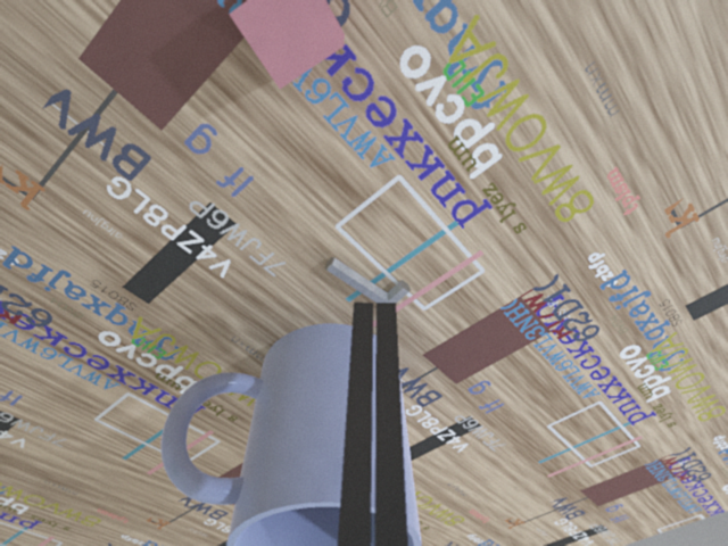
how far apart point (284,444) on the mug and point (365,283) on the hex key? From point (284,444) on the mug to point (365,283) on the hex key it is 0.078 m.
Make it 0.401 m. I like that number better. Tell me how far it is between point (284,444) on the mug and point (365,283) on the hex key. A straight line from point (284,444) on the mug to point (365,283) on the hex key would be 0.078 m long.
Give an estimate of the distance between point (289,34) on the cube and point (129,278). Straight-line distance, point (289,34) on the cube to point (129,278): 0.139 m.
